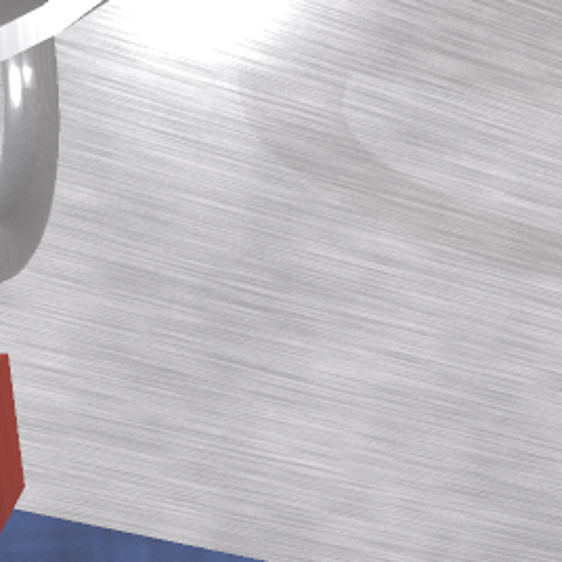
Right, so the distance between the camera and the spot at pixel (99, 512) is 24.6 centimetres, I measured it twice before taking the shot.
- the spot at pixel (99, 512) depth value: 24.6 centimetres
